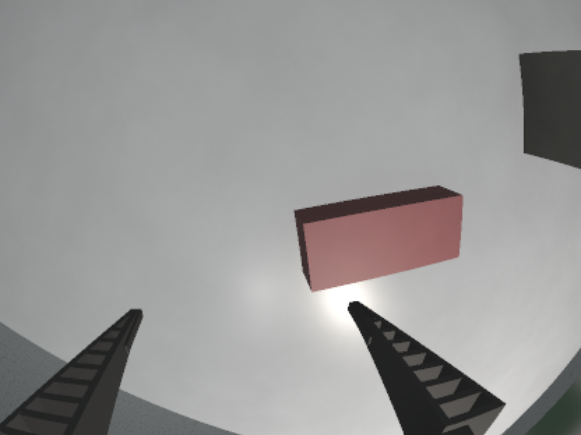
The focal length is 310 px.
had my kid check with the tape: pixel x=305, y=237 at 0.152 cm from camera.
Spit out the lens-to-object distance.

Roughly 0.152 metres. The 0.152 cm figure must have the wrong number or unit.

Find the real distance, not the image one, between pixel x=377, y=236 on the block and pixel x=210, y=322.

0.116 metres

